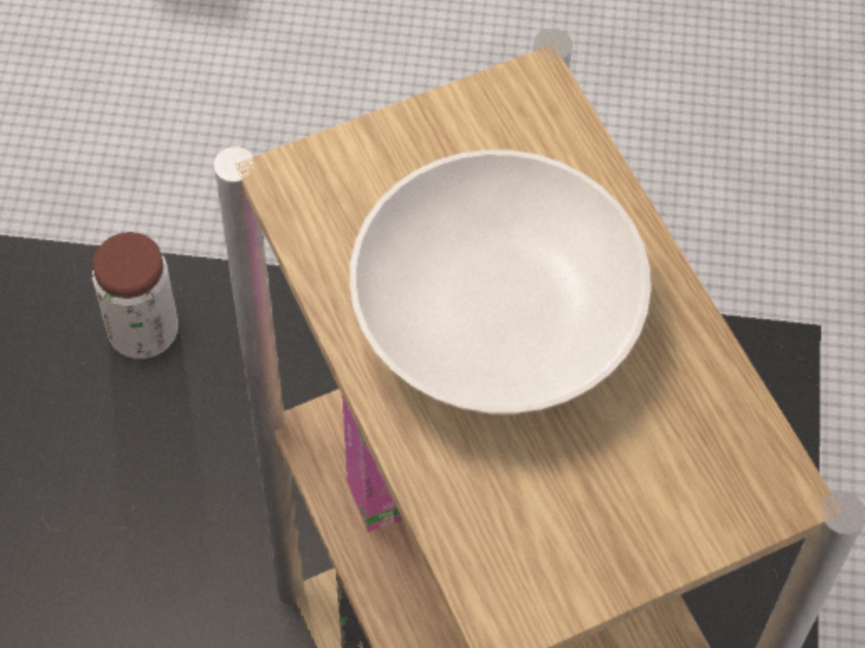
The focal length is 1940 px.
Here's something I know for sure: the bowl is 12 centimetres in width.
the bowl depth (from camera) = 80.4 centimetres
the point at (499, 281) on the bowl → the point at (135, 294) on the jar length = 53.5 centimetres
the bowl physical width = 12 centimetres
